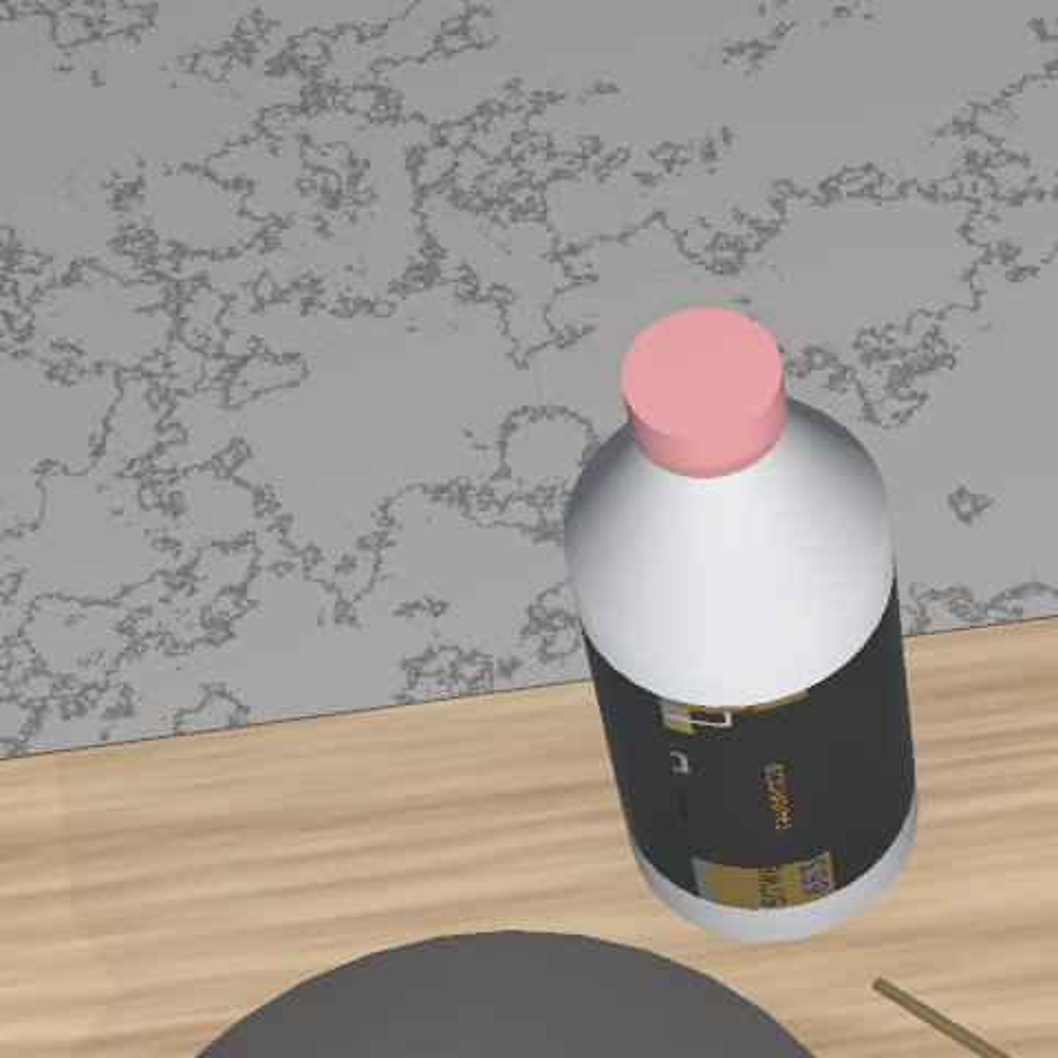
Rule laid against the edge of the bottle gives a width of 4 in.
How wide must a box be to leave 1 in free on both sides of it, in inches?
That comes to 6 in.
